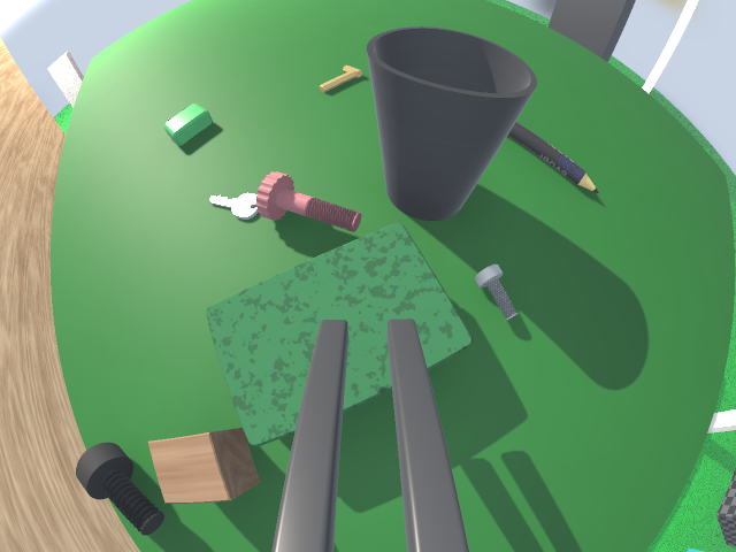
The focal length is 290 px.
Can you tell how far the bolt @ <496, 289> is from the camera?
14.5 centimeters
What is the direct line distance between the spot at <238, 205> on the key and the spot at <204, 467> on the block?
15.5 centimeters
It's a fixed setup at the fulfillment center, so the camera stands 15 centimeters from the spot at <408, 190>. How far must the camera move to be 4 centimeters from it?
11 centimeters
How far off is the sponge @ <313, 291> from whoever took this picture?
11.9 centimeters
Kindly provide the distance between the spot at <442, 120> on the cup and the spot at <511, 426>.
14.4 centimeters
